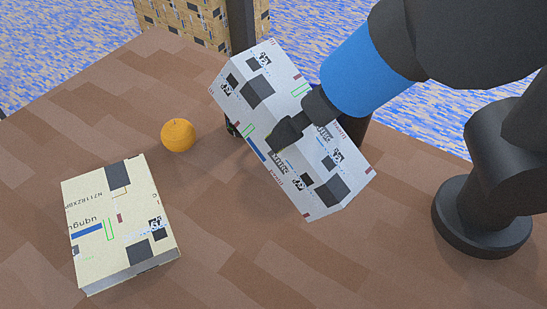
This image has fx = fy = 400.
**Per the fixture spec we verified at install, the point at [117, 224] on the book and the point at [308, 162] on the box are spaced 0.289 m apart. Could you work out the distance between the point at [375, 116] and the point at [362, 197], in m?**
1.294

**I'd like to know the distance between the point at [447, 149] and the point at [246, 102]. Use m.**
1.472

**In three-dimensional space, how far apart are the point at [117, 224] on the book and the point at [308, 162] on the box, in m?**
0.289

